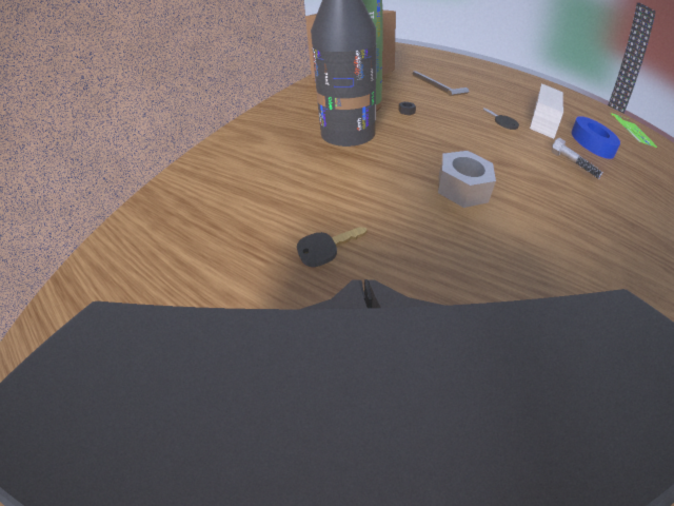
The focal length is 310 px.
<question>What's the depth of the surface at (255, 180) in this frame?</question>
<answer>approximately 23.6 cm</answer>
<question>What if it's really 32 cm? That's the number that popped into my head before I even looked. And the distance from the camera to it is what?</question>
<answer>approximately 23.6 cm</answer>
